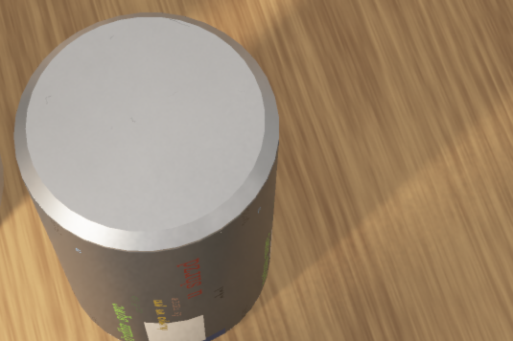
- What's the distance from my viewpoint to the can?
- About 11.8 in.
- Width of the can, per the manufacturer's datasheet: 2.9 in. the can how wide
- It's 2.9 in.
